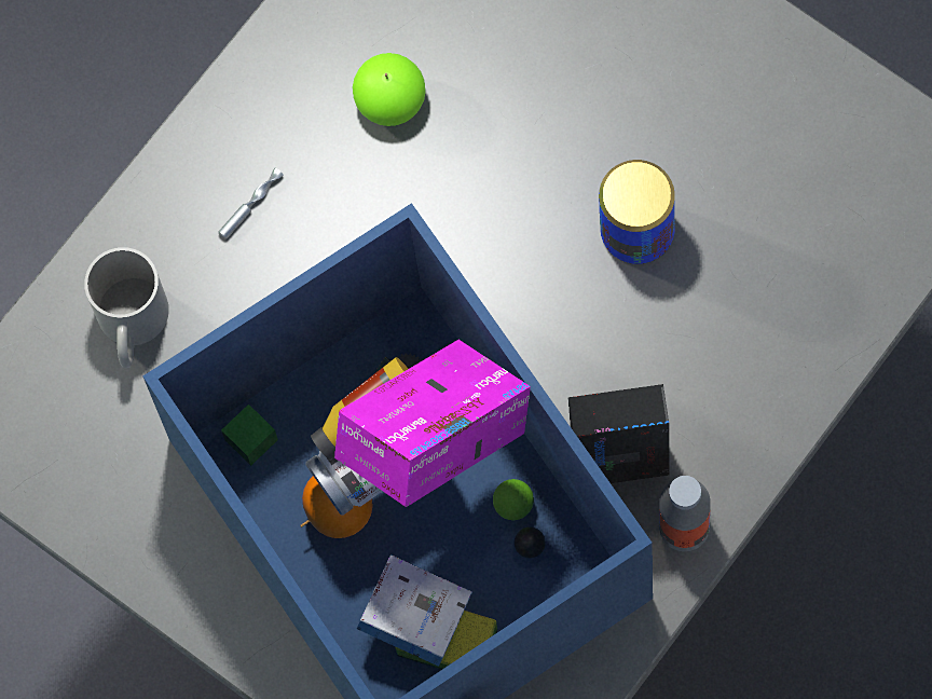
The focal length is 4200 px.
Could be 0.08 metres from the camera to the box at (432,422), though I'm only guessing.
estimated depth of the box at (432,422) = 3.83 metres.
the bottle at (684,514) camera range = 3.97 metres.
